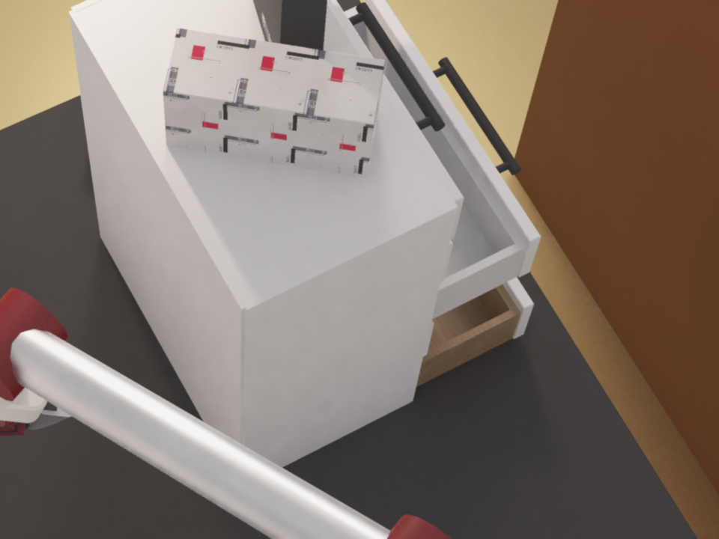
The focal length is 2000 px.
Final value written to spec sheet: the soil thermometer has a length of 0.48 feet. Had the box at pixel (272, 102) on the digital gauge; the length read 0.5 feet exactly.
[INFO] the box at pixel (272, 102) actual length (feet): 0.5
